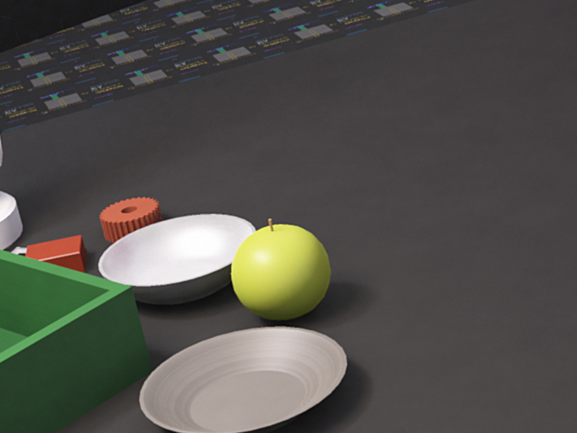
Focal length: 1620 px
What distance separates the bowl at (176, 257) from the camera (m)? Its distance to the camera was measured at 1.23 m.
1.23 m
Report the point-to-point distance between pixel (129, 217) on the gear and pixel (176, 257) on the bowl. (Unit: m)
0.08 m
